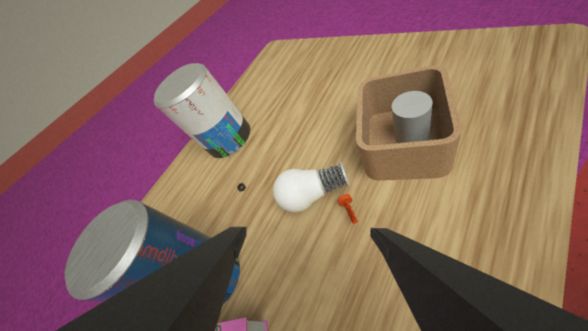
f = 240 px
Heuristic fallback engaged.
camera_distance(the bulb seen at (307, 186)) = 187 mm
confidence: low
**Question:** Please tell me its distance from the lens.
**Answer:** Roughly 230 mm.

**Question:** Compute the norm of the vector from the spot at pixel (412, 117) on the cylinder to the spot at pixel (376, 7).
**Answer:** Roughly 308 mm.

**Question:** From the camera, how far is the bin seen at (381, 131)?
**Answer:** Roughly 272 mm.

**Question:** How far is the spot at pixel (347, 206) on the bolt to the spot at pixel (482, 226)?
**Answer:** Roughly 105 mm.

